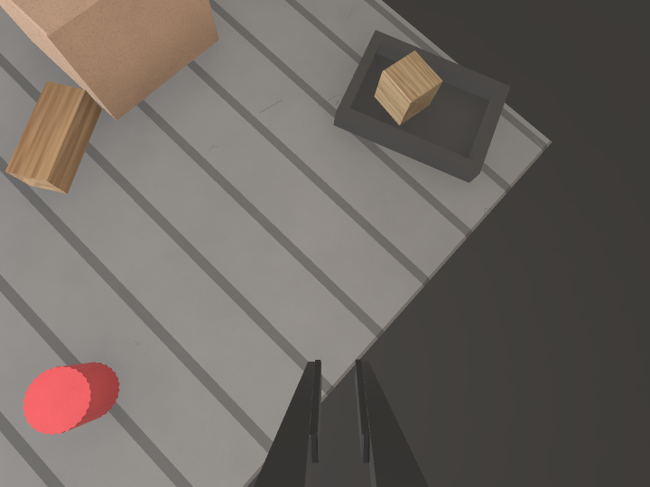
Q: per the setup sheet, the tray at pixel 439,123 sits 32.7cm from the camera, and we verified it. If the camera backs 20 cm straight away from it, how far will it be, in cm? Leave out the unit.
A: 52.7
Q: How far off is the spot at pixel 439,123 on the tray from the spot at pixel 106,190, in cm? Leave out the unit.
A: 27.2
